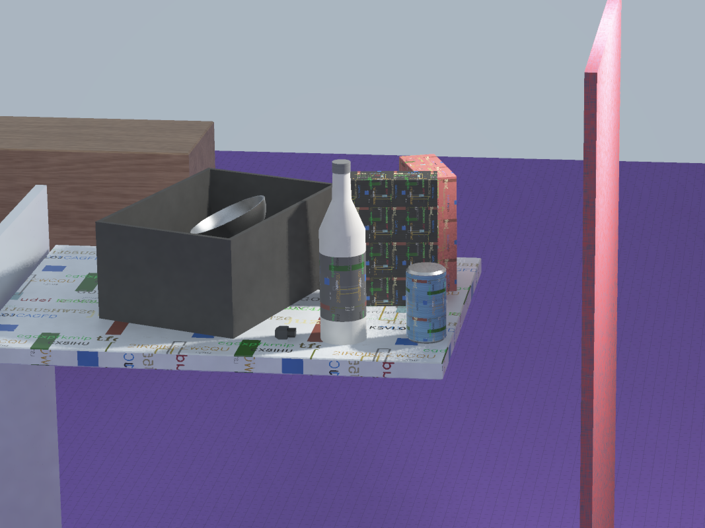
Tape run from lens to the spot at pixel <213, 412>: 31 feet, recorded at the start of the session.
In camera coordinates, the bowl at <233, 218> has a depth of 21.9 feet.
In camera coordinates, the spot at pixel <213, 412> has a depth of 31 feet.
